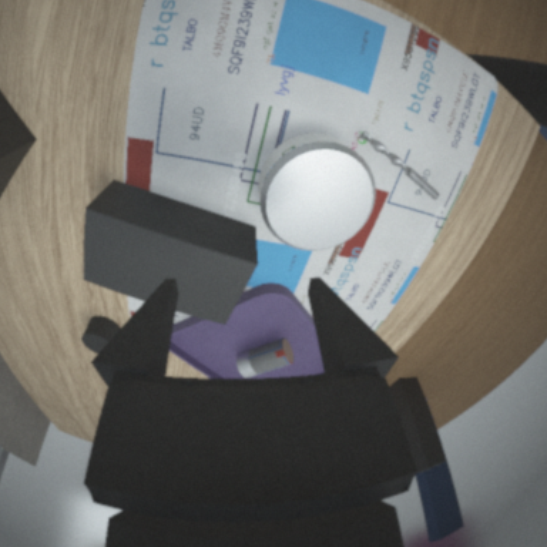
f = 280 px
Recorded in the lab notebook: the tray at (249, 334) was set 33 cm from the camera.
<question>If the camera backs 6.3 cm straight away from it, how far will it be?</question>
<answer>39.3 cm.</answer>
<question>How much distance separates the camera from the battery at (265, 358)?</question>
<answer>About 32 cm.</answer>
